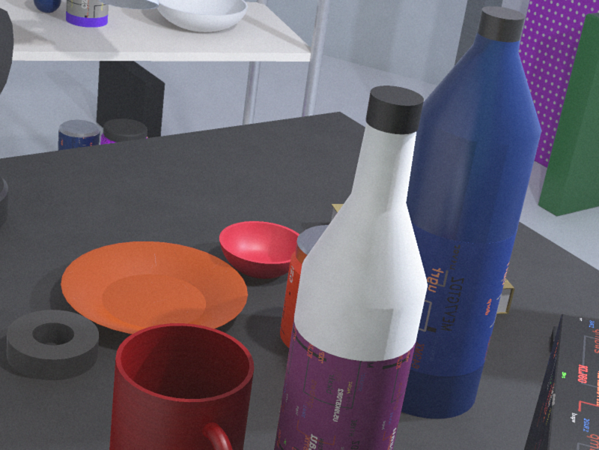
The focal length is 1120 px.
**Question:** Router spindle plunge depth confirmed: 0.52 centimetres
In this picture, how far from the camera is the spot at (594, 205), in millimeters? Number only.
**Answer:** 2893

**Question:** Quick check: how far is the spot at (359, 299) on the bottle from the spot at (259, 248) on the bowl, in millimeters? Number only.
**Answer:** 432

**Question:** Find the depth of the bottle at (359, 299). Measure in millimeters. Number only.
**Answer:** 640

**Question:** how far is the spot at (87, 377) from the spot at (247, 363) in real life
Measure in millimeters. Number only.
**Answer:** 199

